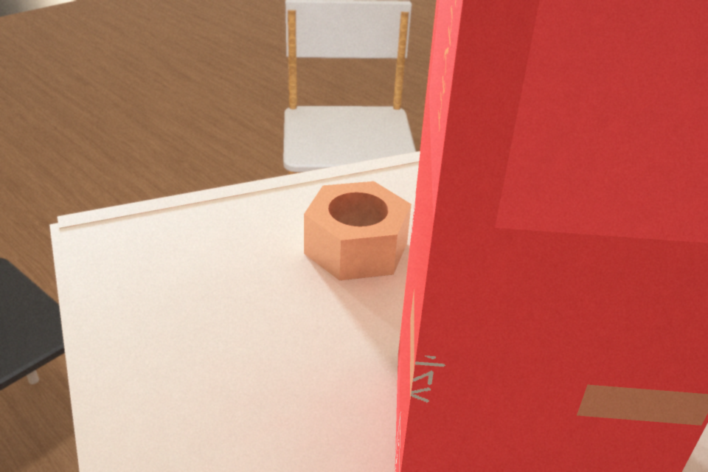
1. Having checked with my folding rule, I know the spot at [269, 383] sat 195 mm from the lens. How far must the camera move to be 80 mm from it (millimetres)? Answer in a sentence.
That comes to 115 mm.
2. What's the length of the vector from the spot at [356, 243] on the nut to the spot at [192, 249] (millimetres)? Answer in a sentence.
In the real scene, the spot at [356, 243] on the nut and the spot at [192, 249] are separated by 58 mm, point to point.
